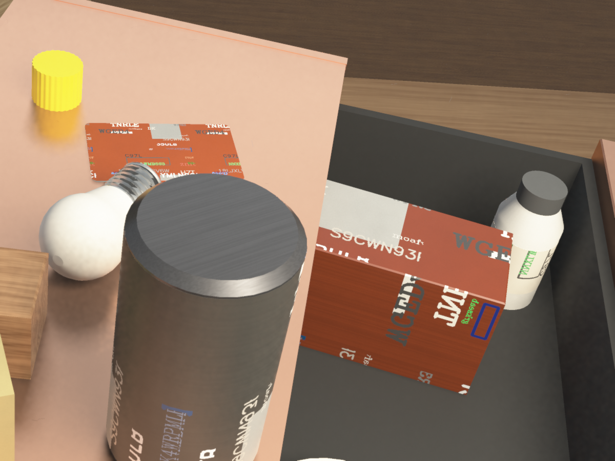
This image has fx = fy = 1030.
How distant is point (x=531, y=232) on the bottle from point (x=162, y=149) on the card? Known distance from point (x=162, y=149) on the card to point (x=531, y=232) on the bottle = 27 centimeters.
27 centimeters.
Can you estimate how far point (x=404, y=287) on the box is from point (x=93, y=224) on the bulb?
21.8 centimeters.
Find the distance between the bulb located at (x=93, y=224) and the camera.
53.6 centimeters.
